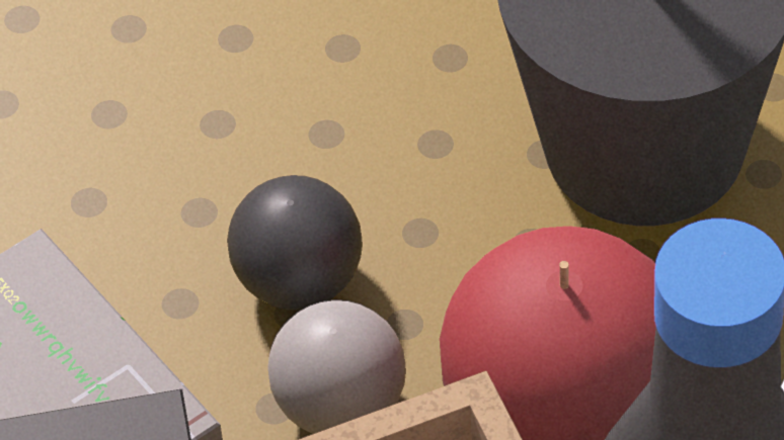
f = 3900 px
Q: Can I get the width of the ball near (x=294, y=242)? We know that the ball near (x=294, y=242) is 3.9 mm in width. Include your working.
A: 3.9 mm can't be right, so I'll go by the picture.
Depth ≈ 114.2 cm
Opposite edges: (227, 242), (362, 242)
Apparent size = 362 - 227 = 135 px
Real size = depth · apparent size / focal length = 114.2 · 135 / 3900 = 4.0 cm
